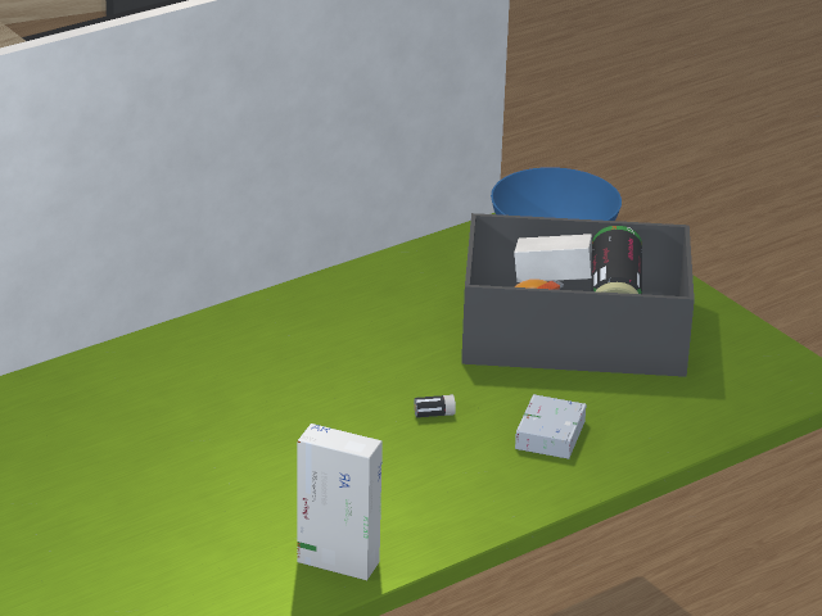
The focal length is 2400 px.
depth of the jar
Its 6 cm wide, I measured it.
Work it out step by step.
Physical size ≈ 6.0 cm (your figure)
Endpoints: (592, 259), (641, 259)
Apparent size = 641 - 592 = 49 px
Distance = focal length · physical size / apparent size = 2400 · 6.0 / 49 = 293.9 cm
